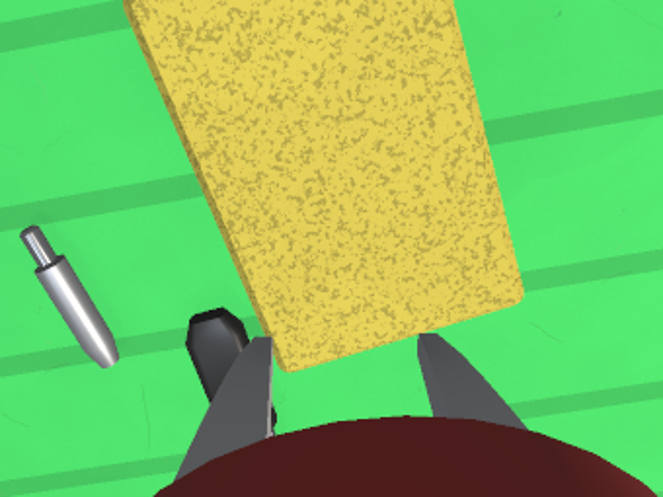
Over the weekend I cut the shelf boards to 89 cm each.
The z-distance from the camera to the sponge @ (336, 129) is 13.1 cm.
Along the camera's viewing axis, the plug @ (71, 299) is 17.8 cm out.
